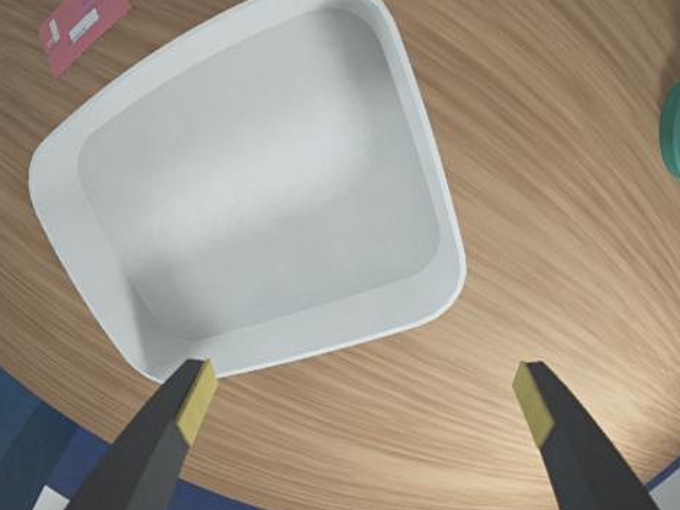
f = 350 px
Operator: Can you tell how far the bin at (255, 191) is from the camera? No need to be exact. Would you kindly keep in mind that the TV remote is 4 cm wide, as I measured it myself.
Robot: Approximately 22 cm
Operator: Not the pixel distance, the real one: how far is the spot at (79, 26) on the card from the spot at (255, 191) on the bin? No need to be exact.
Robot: Approximately 19 cm
